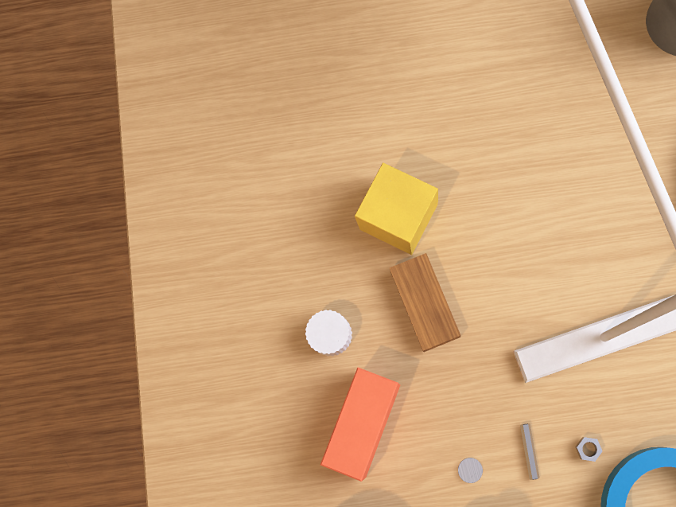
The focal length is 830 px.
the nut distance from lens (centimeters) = 72.1
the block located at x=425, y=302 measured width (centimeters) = 3.6
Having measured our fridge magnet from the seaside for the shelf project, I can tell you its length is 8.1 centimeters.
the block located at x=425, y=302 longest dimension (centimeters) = 8.2
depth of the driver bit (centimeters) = 72.6
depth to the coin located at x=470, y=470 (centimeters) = 73.2
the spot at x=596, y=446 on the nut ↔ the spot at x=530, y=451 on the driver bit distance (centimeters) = 5.8
